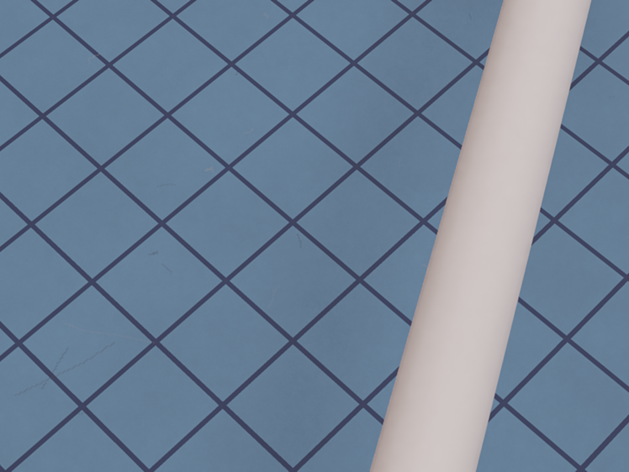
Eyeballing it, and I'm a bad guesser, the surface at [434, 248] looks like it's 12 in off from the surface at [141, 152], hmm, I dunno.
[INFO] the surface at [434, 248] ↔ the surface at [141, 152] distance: 11 in
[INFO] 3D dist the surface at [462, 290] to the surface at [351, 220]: 10 in
